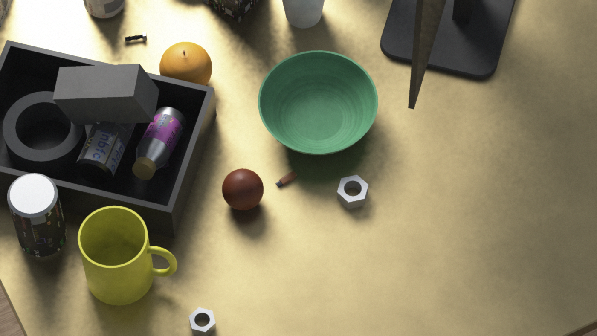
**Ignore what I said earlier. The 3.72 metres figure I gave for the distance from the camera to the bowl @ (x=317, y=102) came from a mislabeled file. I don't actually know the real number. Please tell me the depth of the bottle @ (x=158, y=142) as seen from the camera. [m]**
2.72 metres.

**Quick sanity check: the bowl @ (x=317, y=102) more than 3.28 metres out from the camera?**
Nope.

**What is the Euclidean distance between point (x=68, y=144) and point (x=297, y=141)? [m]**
0.32 metres.

